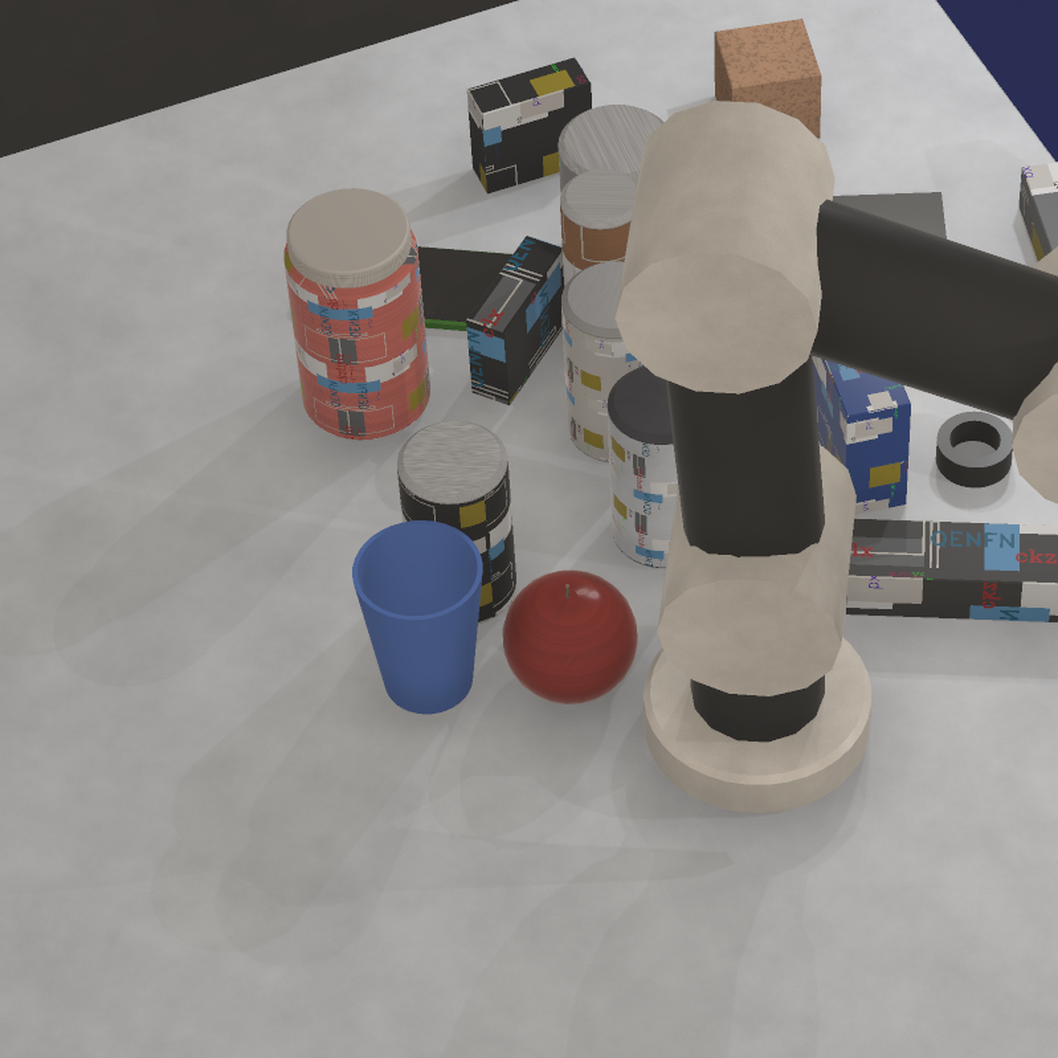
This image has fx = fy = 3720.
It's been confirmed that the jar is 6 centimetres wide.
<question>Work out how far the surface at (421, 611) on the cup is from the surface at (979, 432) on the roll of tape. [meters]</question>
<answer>About 0.28 m</answer>
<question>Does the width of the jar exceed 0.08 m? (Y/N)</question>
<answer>N</answer>
